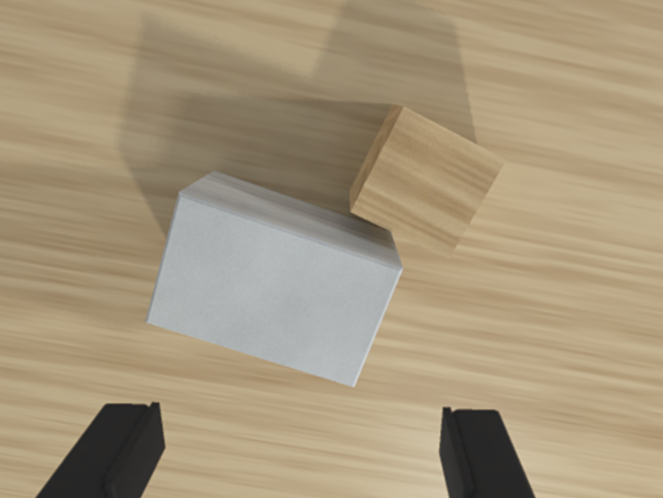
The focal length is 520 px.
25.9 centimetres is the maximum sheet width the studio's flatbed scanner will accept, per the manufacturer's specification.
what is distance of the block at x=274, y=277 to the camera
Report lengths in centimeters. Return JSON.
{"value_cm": 18}

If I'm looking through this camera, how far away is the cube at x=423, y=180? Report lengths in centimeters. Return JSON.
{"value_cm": 18}

